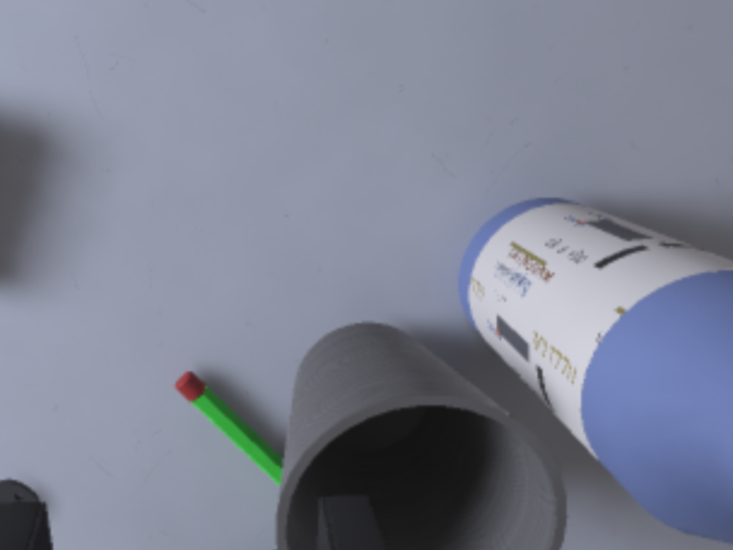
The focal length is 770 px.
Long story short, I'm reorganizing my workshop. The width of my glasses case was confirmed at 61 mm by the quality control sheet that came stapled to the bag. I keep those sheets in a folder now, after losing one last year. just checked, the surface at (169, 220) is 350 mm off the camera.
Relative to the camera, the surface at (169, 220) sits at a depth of 350 mm.
